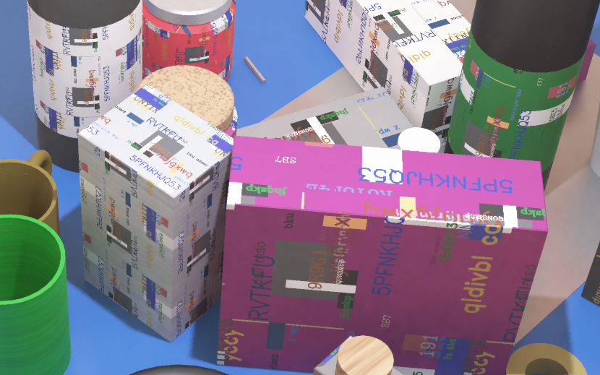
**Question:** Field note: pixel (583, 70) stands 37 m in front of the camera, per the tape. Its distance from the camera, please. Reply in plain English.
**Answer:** 37 m can't be right. It looks like about 1.271 m.

